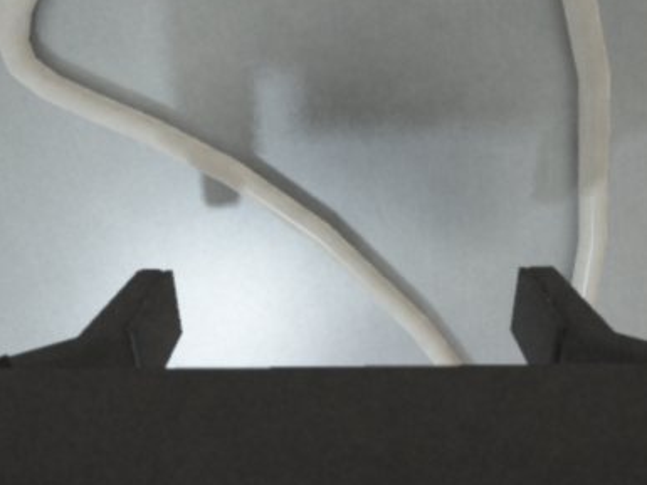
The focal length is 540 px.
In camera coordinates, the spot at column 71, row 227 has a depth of 0.145 meters.
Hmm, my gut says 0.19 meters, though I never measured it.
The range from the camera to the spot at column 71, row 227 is 0.145 meters.
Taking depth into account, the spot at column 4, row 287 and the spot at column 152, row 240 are 0.045 meters apart.
